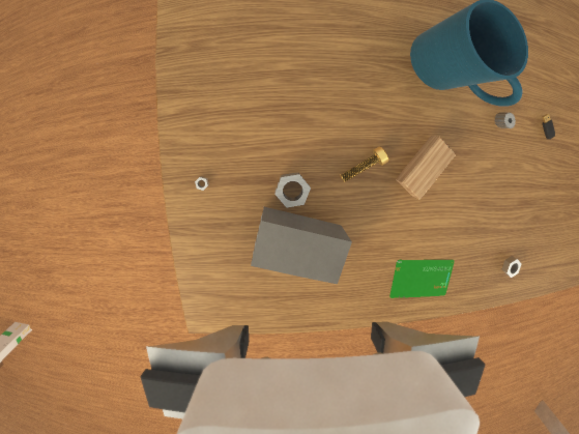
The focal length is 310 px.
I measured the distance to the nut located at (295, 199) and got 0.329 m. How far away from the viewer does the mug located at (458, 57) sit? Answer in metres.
0.215
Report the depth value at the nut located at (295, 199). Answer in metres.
0.329
